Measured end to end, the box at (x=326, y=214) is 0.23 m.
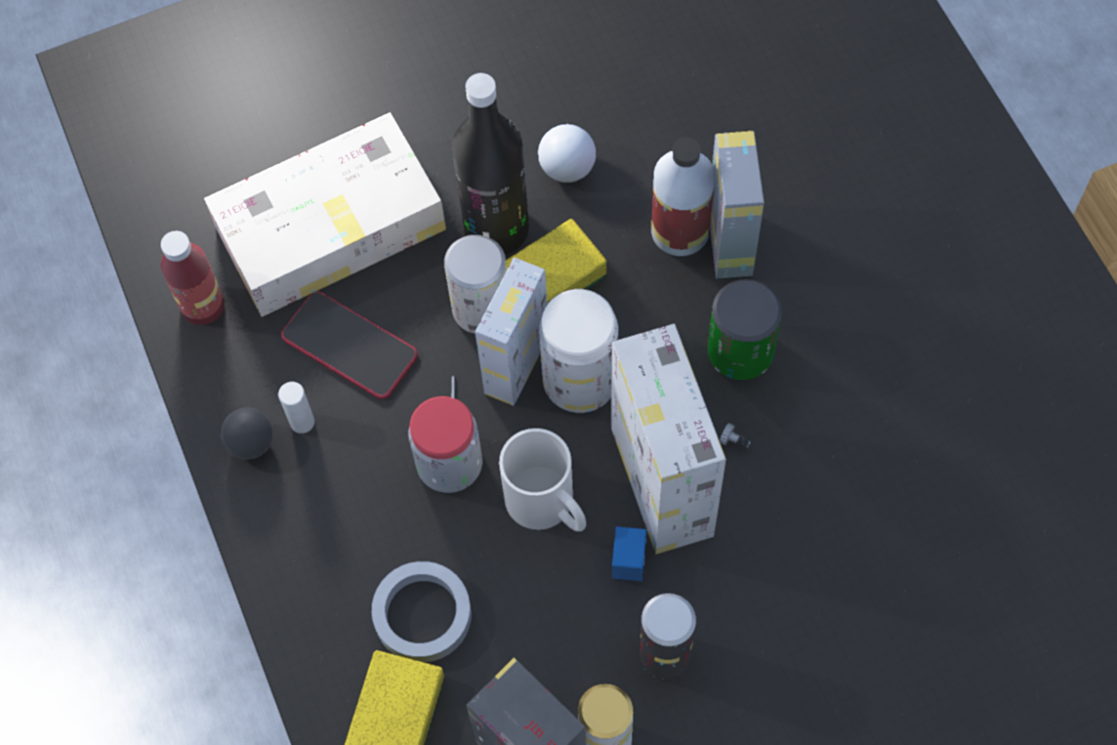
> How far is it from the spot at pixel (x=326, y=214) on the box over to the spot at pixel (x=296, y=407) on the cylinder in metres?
about 0.23 m
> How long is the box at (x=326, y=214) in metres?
0.23 m
